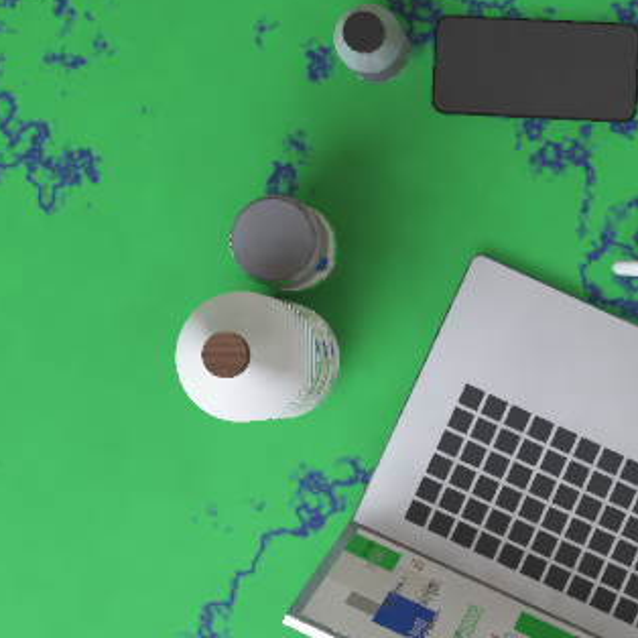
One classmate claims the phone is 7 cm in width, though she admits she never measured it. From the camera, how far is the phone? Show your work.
Actual size ≈ 7.4 cm
Opposite edges: (533, 116), (538, 19)
Size in the image = √((538 − 533)² + (116 − 19)²) = 97 px
Focal length ≈ 2910 px
Distance = focal length × actual size / size in the image = 2910 × 7.4 / 97 = 222.0 cm
